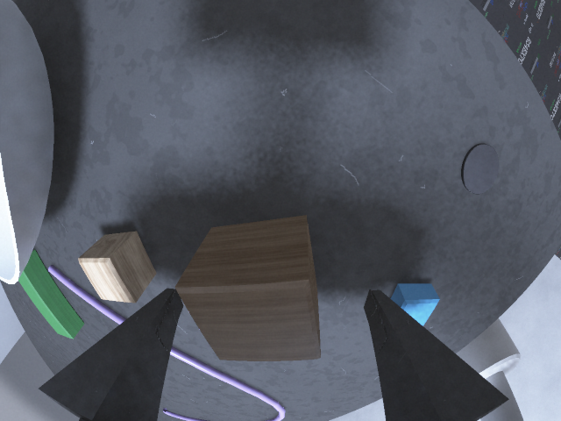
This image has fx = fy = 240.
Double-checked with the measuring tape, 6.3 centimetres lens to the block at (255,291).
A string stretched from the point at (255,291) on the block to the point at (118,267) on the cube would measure 7 centimetres.
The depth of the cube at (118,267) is 9 centimetres.
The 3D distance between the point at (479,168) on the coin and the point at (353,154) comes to 5.9 centimetres.
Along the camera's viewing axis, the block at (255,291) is 6.3 centimetres out.
